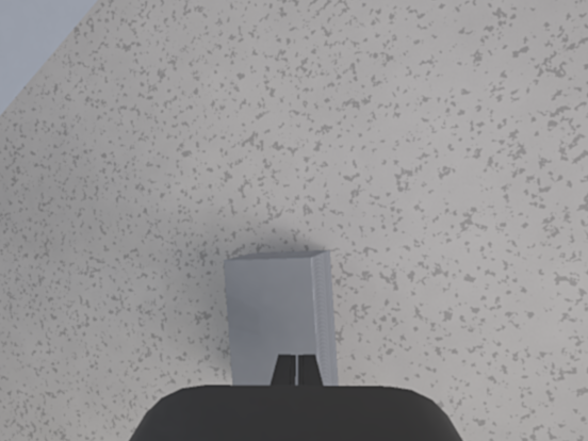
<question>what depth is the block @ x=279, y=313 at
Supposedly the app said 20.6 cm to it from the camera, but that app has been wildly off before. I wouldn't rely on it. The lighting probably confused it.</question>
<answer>17 cm</answer>
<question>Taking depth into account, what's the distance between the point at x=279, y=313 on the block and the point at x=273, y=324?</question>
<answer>0.6 cm</answer>
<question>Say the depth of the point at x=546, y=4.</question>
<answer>16.3 cm</answer>
